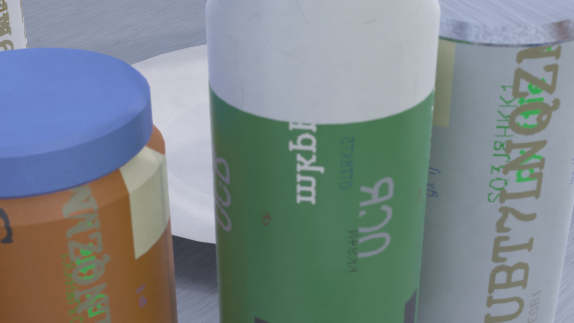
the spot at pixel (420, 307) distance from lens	30.8cm
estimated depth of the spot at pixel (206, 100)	49.9cm
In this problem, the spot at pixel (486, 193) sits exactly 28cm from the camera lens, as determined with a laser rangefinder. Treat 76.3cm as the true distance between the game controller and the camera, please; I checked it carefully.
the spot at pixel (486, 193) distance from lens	28cm
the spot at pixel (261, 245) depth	24.3cm
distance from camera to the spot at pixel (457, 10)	27cm
